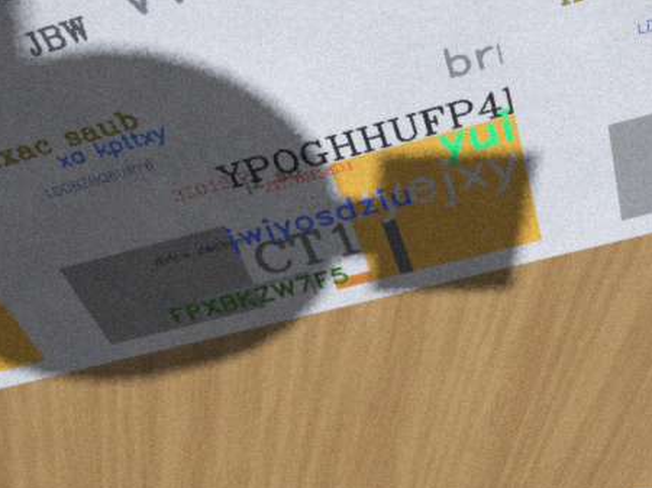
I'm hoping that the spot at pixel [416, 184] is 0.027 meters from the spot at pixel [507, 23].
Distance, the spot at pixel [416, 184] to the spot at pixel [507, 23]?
0.033 meters.
